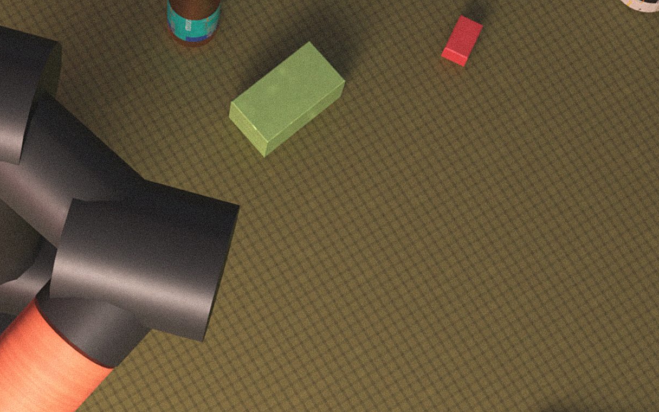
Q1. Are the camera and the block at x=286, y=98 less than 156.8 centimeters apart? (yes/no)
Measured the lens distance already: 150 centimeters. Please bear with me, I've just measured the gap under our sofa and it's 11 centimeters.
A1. yes

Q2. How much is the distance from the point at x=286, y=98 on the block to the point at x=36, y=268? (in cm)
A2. The direct distance between the point at x=286, y=98 on the block and the point at x=36, y=268 works out to 29.2 centimeters.

